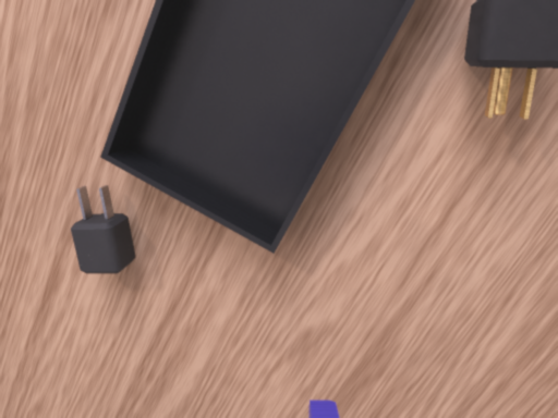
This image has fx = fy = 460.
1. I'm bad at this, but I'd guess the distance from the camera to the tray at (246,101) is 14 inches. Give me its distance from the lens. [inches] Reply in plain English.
The camera is 8.5 inches from the tray at (246,101).
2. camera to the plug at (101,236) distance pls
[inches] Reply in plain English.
It's 9.2 inches away.
